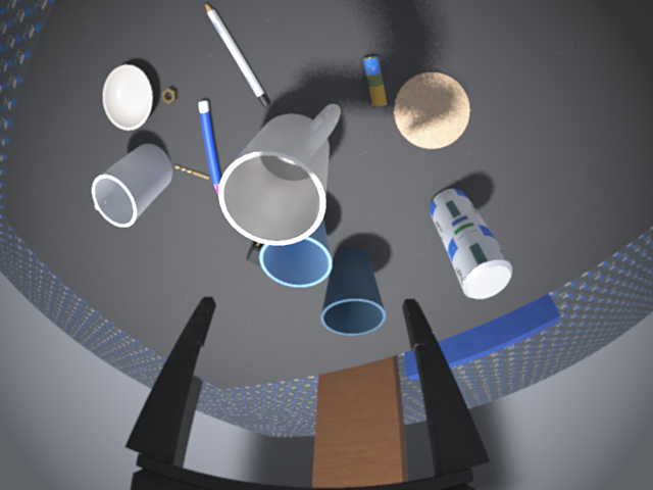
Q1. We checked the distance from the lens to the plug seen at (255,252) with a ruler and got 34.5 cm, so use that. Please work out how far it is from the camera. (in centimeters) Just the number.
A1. 34.5

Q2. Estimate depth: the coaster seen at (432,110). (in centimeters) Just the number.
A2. 24.1

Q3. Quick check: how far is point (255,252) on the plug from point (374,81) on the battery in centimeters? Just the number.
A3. 24.9

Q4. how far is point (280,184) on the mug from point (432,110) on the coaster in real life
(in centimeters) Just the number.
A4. 18.4

